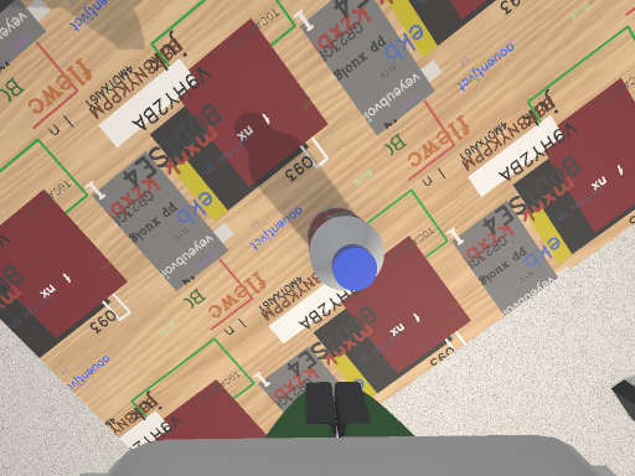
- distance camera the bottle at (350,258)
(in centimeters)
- 24.8 centimetres.
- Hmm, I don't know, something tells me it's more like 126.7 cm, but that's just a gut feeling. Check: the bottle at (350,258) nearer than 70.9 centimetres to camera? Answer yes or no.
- Yes.
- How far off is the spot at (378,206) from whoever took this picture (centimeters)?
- 39.4 centimetres.
